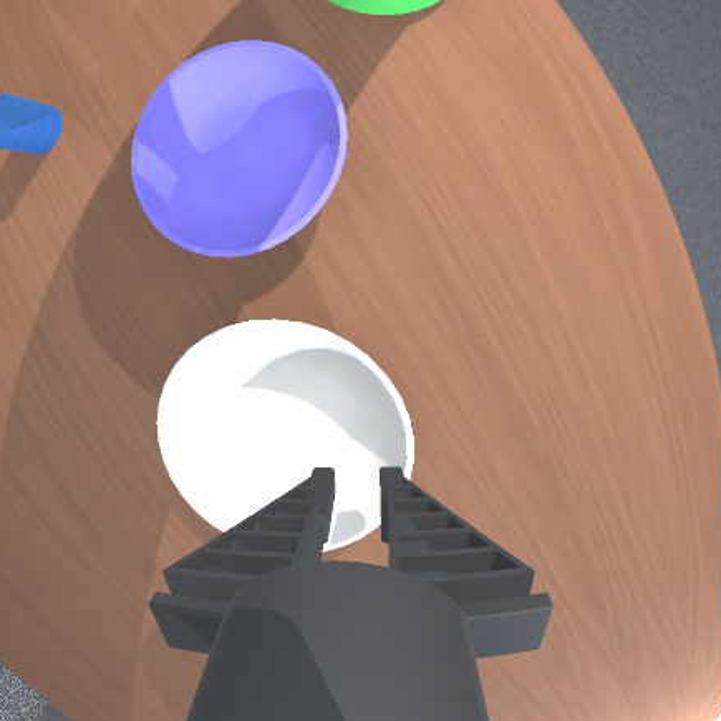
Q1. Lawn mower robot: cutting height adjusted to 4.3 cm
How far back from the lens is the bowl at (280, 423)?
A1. 23.5 cm

